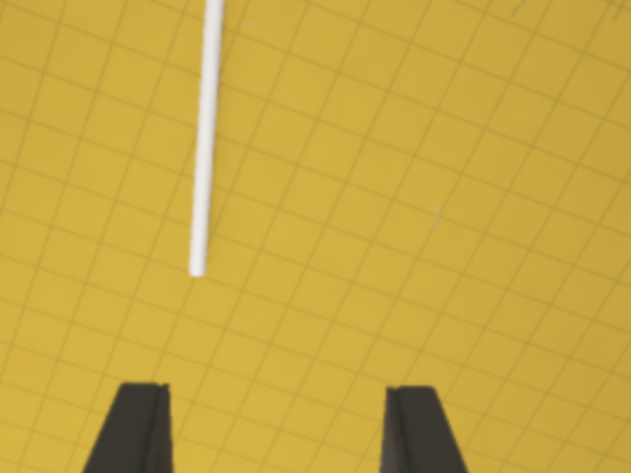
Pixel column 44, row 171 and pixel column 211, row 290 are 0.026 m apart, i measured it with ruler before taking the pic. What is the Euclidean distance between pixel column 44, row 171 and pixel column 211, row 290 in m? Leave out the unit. 0.026
